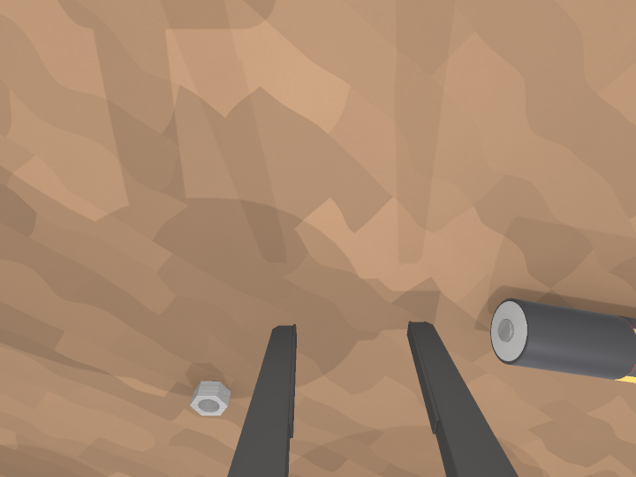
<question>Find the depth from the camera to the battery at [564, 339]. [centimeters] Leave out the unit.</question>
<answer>12.1</answer>
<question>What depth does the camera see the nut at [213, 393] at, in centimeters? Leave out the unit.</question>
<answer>15.6</answer>
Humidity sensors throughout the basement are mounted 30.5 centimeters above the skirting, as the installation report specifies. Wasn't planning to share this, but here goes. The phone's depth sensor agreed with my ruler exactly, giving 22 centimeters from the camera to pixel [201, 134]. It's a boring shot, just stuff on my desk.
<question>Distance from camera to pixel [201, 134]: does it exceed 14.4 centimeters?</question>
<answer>Yes.</answer>
